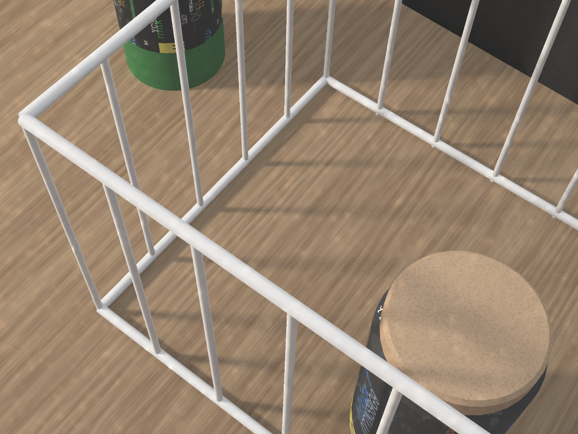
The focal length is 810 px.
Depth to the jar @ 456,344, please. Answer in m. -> 0.349 m.
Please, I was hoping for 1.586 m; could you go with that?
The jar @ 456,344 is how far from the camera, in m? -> 0.349 m.
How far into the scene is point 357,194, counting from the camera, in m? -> 0.56 m.
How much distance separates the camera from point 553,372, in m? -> 0.495 m.
